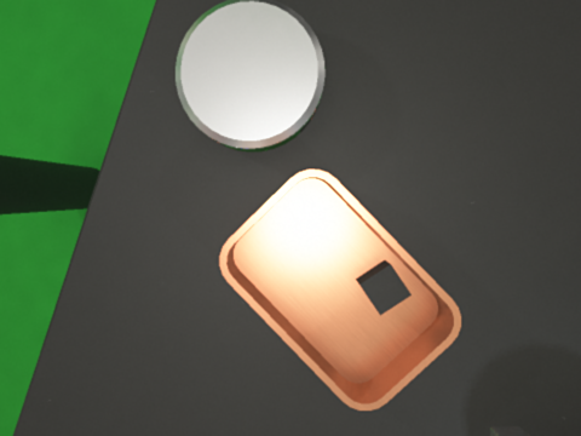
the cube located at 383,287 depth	31.6 cm
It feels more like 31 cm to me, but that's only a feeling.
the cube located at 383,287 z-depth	31.6 cm
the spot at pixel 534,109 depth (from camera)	33.5 cm
